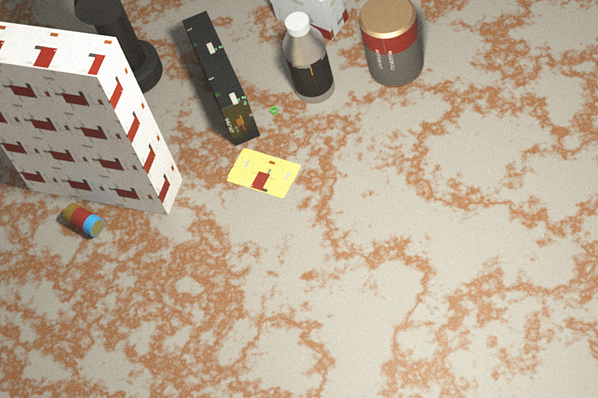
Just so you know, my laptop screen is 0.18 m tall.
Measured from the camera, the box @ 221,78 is 1.65 m away.
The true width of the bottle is 0.05 m.
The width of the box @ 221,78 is 0.04 m.
